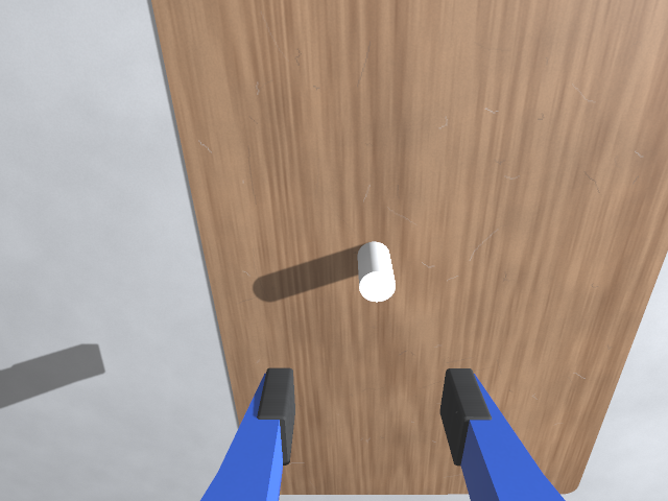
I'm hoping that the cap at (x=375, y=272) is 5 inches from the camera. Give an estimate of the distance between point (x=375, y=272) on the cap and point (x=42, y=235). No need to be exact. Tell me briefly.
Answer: Just about 6 inches.
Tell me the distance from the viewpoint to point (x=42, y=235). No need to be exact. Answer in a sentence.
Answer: That's 8 inches.
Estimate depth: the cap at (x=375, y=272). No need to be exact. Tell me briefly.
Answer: Close to 7 inches.
